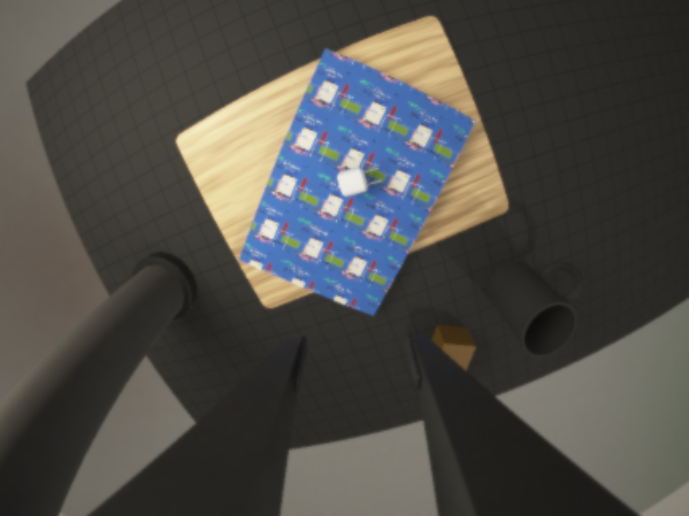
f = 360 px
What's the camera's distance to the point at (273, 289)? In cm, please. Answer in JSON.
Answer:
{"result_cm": 42}
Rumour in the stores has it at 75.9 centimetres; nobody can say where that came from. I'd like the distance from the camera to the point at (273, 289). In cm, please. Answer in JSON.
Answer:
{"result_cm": 42}
